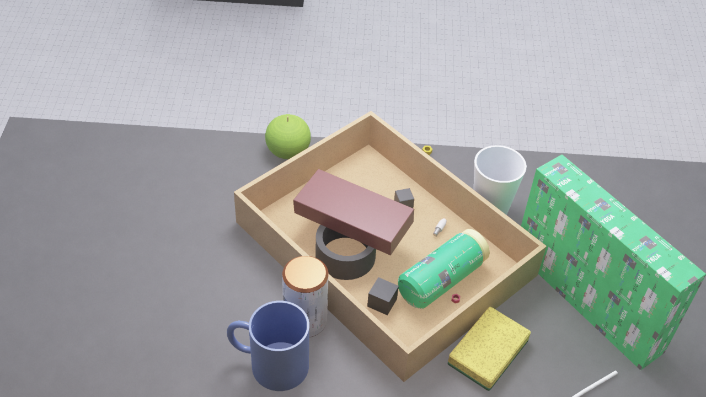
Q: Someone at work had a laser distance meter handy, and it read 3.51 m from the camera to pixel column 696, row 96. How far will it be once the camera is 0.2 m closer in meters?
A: 3.31 m.
